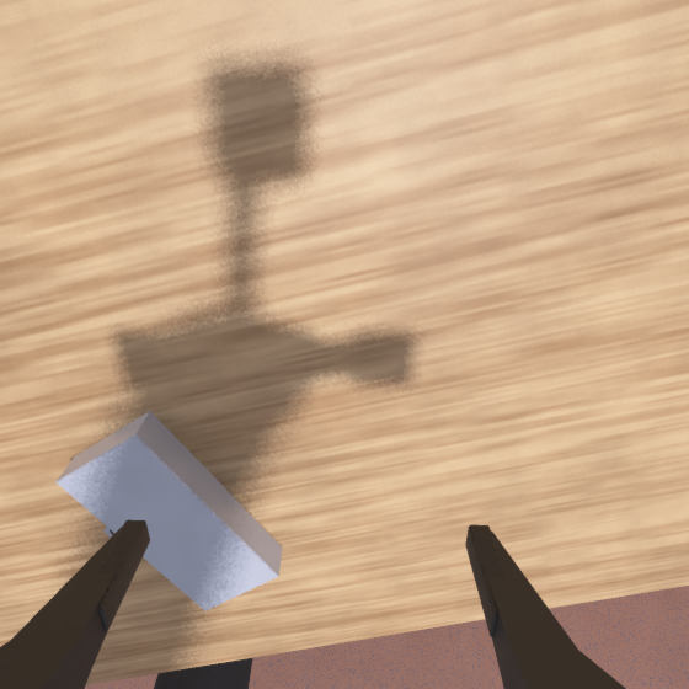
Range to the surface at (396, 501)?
31.1 centimeters, roughly.
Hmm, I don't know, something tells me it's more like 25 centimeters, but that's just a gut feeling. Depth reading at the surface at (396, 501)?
31.1 centimeters from the camera.
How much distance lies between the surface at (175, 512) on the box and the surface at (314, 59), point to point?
24.6 centimeters
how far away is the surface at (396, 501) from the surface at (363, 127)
About 22.1 centimeters.
